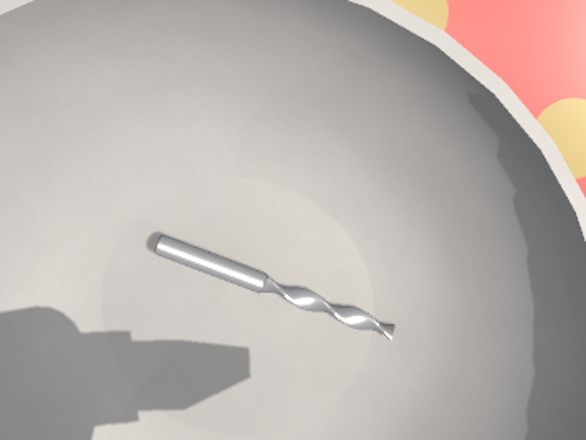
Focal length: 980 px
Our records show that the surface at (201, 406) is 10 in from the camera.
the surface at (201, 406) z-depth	10 in
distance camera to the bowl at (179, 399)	10 in
